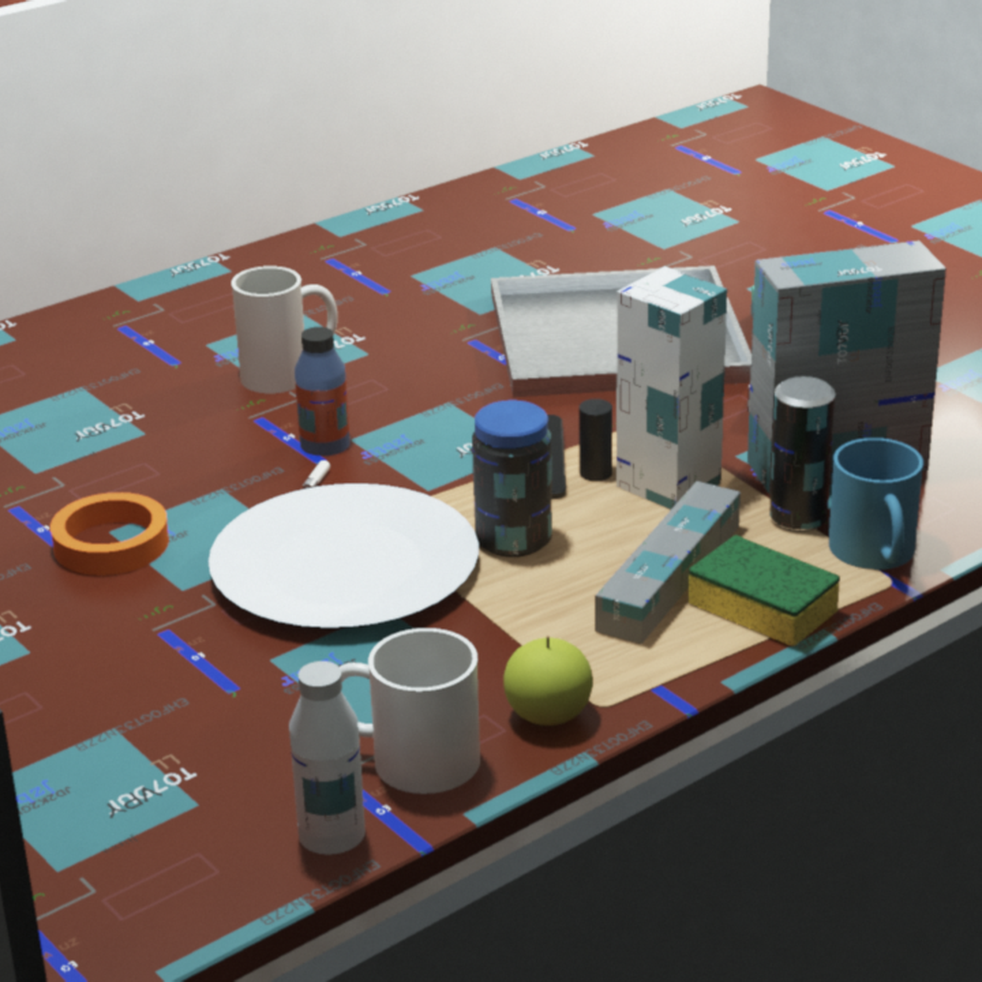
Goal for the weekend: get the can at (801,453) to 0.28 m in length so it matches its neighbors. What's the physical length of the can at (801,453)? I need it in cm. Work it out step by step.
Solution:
Distance ≈ 200.6 cm
Edge pixels: (798, 531), (805, 377)
Apparent span = √((805 - 798)² + (531 - 377)²) = 154 px
Focal length ≈ 2260 px
Physical span = distance · apparent span / focal length = 200.6 · 154 / 2260 = 13.7 cm
